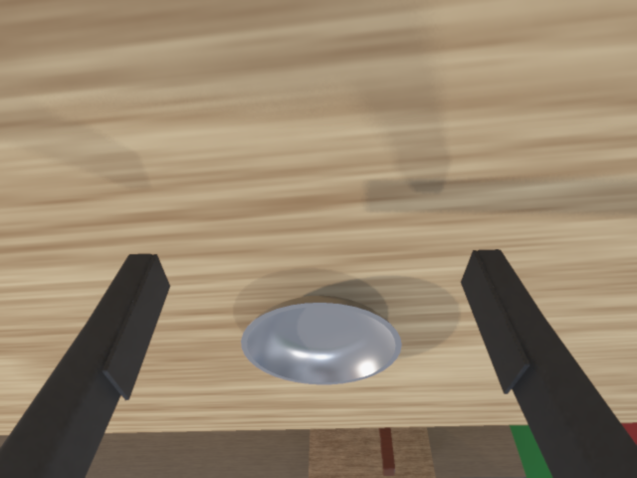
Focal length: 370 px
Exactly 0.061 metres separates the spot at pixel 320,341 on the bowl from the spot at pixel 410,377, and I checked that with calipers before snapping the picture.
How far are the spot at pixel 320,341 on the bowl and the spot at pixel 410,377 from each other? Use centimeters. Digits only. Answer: 6.1
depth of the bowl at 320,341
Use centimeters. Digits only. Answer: 16
